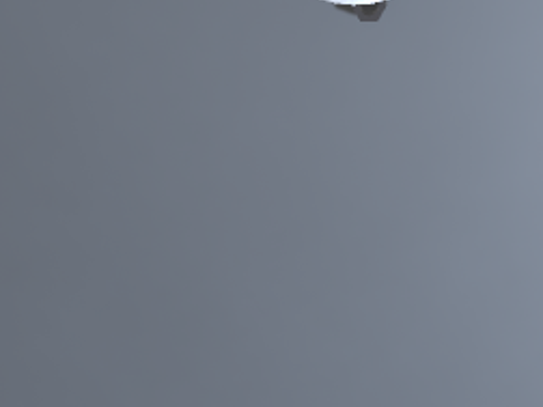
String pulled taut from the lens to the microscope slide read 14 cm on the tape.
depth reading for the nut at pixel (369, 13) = 35 cm.
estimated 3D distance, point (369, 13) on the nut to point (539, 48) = 8 cm.
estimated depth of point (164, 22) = 37 cm.
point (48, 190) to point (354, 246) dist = 15 cm.
